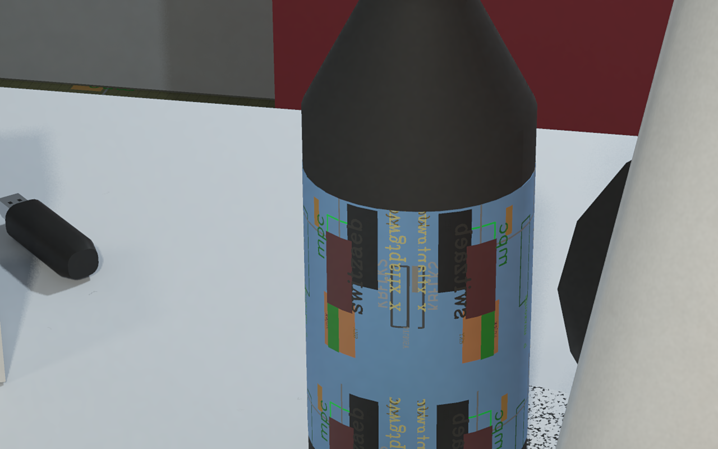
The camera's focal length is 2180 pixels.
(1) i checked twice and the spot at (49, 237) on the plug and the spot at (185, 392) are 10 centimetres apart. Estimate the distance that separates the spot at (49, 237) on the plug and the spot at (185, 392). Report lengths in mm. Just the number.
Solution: 100
